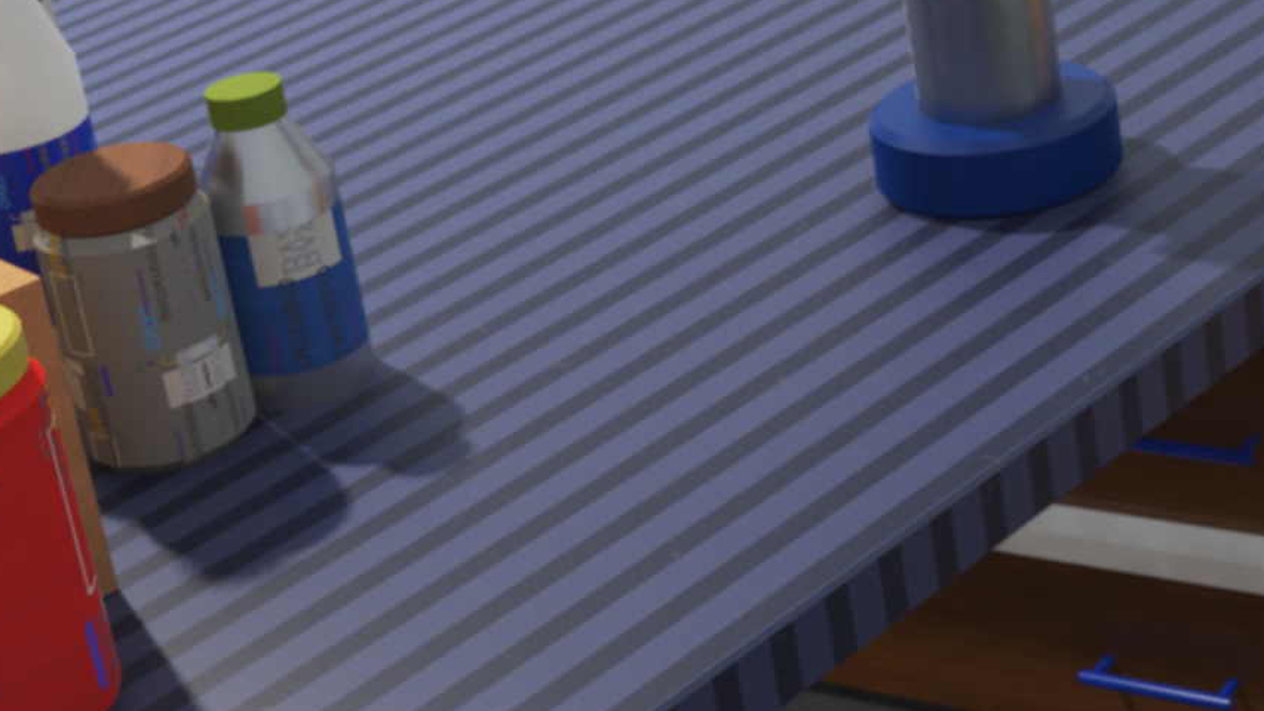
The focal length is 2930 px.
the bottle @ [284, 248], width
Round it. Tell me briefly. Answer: Probably around 2 inches.
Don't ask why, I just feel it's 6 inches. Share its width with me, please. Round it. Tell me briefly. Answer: That'd be about 2 inches.
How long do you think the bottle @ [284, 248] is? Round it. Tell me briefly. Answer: About 5 inches.
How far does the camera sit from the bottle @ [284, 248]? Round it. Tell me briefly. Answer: Close to 44 inches.
